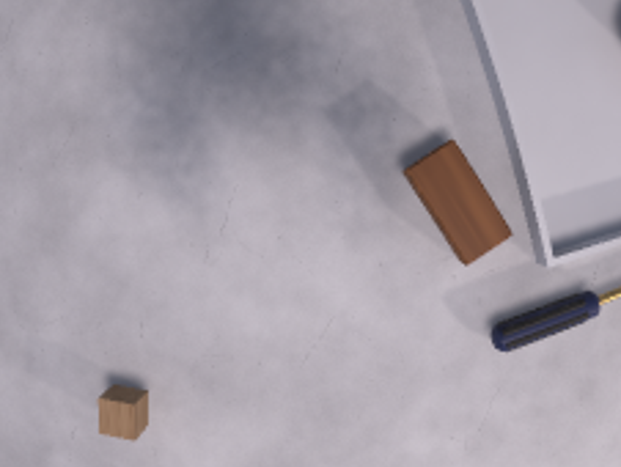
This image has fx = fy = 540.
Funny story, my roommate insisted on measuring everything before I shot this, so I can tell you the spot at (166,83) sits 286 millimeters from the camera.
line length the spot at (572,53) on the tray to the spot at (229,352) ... 259 millimeters
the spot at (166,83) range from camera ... 286 millimeters
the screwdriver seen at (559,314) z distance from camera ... 266 millimeters
